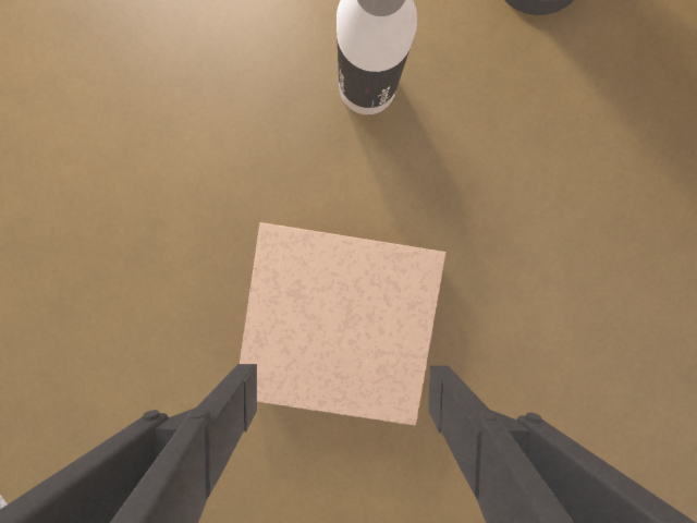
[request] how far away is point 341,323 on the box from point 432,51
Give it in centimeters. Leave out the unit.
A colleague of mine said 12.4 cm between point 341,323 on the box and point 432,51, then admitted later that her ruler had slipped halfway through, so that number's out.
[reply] 25.3
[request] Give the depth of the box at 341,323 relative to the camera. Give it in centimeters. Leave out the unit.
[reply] 25.7
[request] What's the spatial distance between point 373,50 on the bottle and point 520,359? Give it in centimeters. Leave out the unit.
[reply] 28.8
